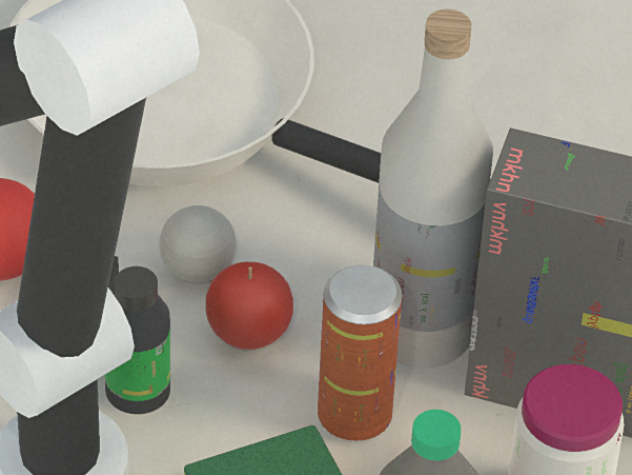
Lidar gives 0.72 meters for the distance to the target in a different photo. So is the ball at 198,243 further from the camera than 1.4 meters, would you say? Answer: yes
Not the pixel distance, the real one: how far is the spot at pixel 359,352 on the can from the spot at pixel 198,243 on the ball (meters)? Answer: ~0.19 meters
